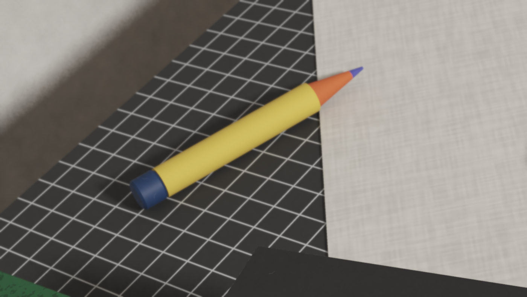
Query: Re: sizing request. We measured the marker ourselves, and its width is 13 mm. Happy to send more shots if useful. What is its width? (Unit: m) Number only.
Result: 0.013
